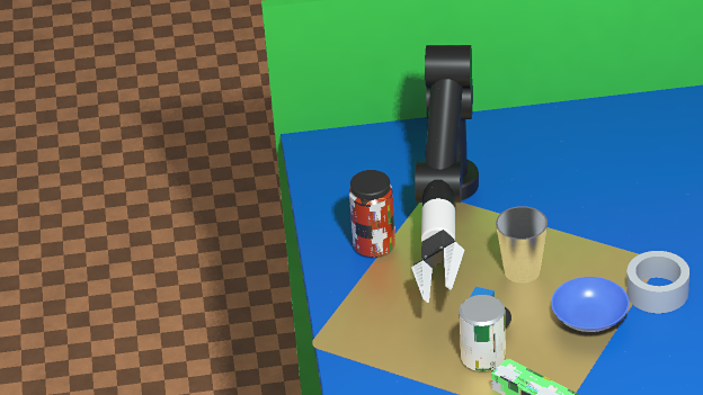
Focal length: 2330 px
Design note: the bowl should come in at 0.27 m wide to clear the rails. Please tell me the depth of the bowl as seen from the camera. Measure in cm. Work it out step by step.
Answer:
Real span ≈ 12.8 cm
Edges: (551, 304), (628, 304)
Apparent span = 628 - 551 = 77 px
Depth = focal length * real span / apparent span = 2330 * 12.8 / 77 = 387.3 cm
